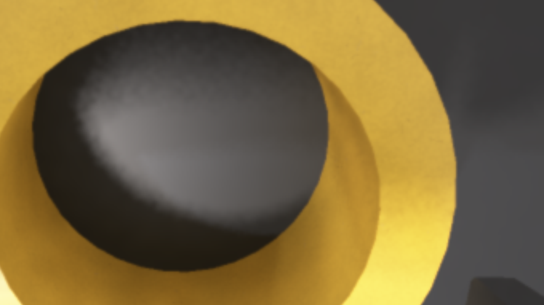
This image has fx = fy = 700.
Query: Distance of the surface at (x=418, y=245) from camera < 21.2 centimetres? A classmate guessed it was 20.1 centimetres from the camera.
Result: Yes.
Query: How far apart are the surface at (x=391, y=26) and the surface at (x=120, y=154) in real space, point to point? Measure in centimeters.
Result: roughly 8.1 centimetres
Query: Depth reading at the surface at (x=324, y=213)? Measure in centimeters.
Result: It's 17.6 centimetres away.
